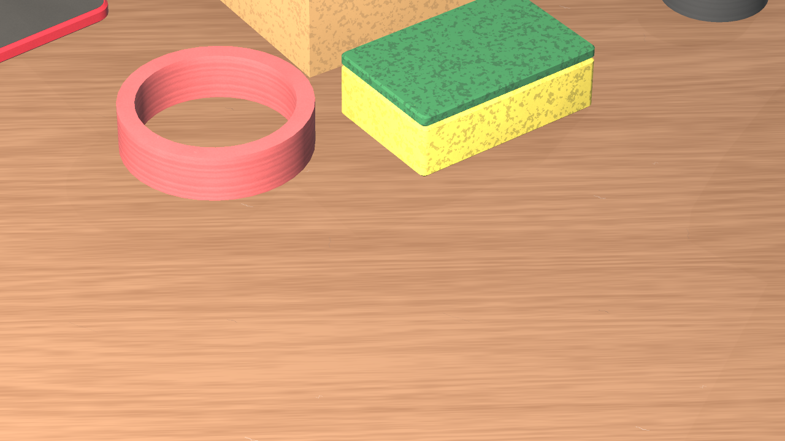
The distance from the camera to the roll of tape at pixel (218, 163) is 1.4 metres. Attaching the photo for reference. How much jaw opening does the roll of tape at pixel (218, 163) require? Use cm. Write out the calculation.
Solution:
Depth = 140.0 cm (given)
Edge pixels: (117, 123), (314, 123)
Apparent size = 314 - 117 = 197 px
Focal length ≈ 2860 px
True size = depth · apparent size / focal length = 140.0 · 197 / 2860 = 9.6 cm
